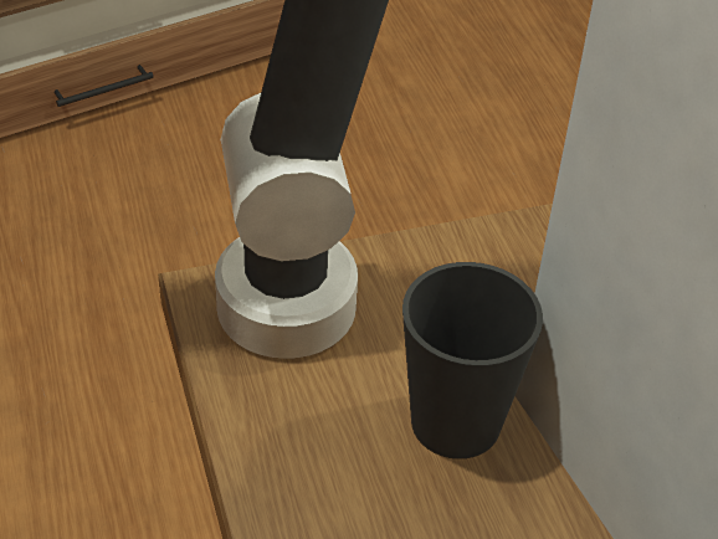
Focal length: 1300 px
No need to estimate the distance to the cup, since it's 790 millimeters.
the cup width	69 millimeters
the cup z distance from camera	790 millimeters
